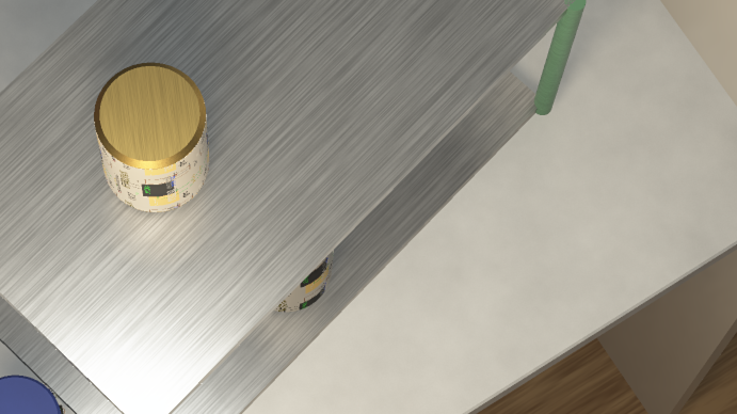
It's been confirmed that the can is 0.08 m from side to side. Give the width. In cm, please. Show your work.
True size = 8.0 cm (as stated)
Answer: 8.0 cm
